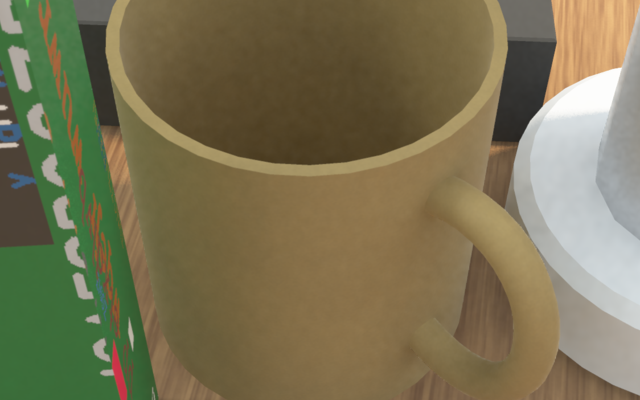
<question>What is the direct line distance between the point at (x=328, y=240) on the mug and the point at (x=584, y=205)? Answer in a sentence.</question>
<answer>Going straight from the point at (x=328, y=240) on the mug to the point at (x=584, y=205) covers 3.6 in.</answer>
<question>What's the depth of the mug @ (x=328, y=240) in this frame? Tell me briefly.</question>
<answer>The camera depth at the mug @ (x=328, y=240) is 9.2 in.</answer>
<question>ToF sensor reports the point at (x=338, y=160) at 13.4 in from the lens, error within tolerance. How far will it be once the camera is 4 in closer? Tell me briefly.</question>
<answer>That would be 9.4 in.</answer>
